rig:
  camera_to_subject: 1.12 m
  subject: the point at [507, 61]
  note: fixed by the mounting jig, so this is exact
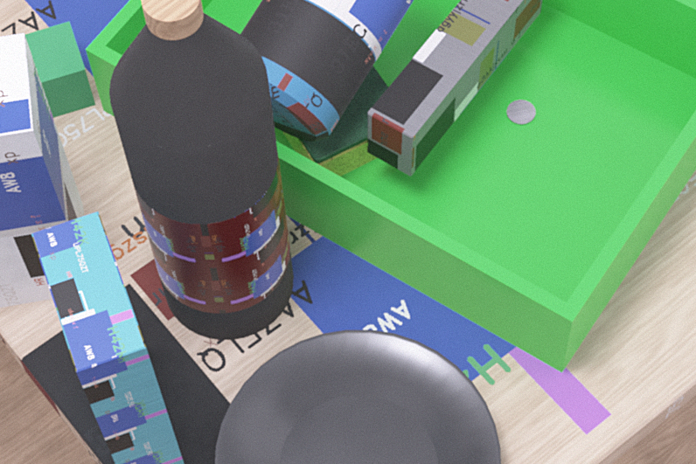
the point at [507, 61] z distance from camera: 1.12 m.
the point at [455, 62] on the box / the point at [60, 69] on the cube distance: 0.27 m.
